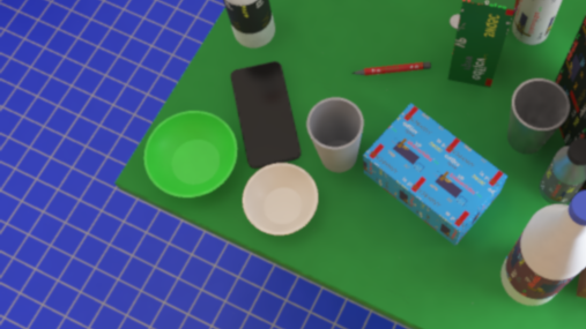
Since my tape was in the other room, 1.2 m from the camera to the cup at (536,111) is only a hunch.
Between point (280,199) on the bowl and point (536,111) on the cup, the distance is 0.36 m.
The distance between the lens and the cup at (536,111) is 1.08 m.
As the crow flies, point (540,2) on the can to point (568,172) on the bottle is 0.24 m.
